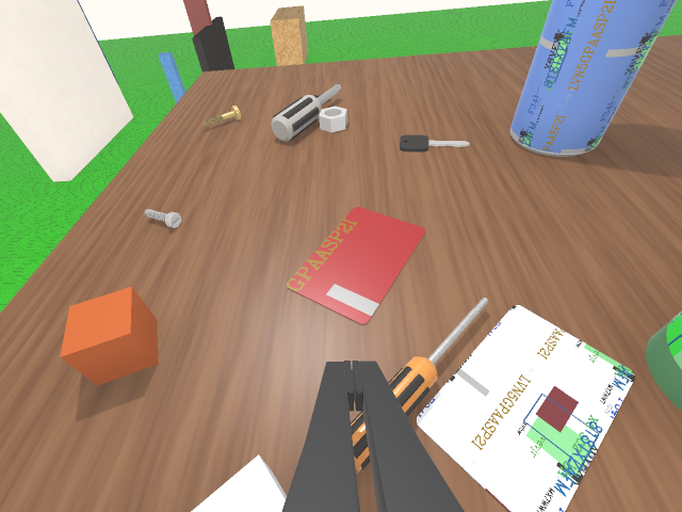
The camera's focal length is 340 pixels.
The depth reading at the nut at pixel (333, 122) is 32.3 centimeters.
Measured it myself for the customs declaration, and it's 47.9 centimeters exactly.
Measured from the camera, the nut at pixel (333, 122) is 47.9 centimeters away.
